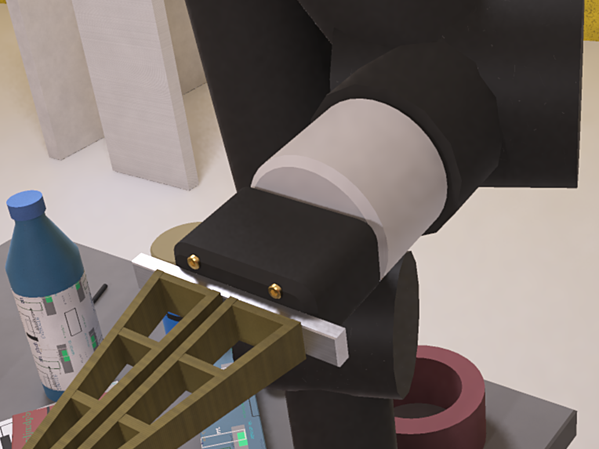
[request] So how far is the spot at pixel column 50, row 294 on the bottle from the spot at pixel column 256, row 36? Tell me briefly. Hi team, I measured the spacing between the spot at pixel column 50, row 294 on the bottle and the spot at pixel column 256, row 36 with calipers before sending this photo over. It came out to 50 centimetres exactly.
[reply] No need to estimate: it's 50 centimetres.
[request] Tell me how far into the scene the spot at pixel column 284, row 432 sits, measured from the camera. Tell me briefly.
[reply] That's 90 centimetres.
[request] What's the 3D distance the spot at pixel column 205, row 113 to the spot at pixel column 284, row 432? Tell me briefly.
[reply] It comes to 276 centimetres.
